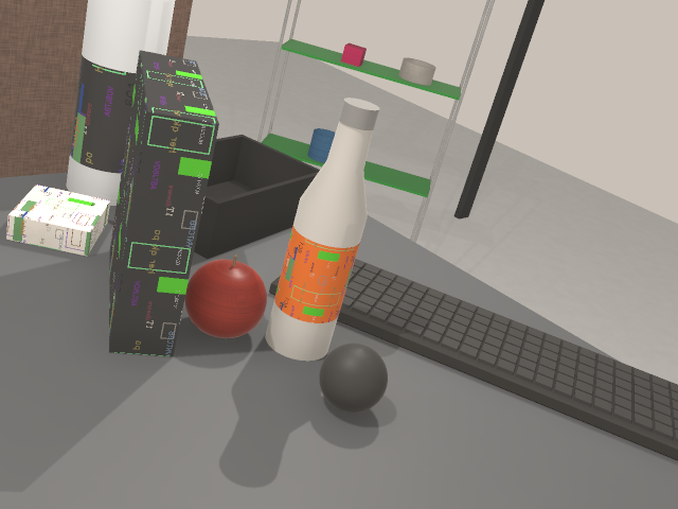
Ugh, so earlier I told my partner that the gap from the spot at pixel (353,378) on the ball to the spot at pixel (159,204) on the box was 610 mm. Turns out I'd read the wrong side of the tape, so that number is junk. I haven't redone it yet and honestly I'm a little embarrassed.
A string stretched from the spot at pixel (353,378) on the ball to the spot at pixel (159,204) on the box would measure 201 mm.
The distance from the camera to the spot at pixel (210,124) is 569 mm.
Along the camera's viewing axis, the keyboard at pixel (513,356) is 772 mm out.
